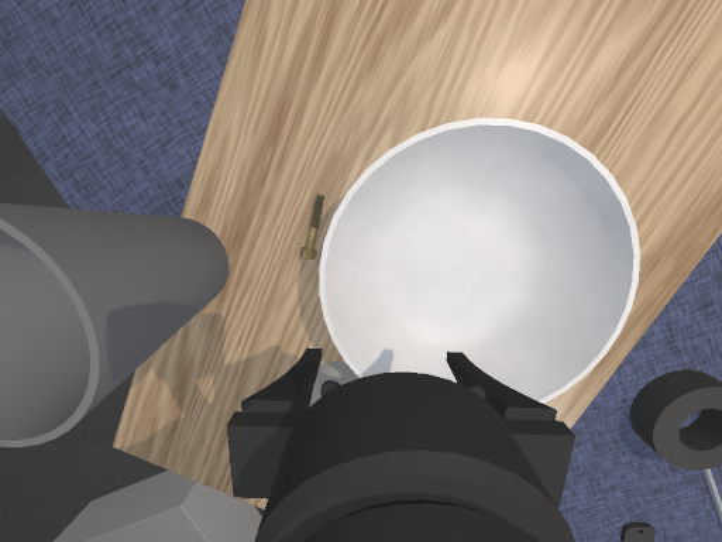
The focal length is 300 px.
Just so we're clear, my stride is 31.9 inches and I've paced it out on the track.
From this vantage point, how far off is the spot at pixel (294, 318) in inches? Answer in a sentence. It's roughly 8.4 inches from the lens.
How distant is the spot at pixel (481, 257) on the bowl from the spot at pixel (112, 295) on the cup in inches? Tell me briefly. Somewhere around 7.3 inches.
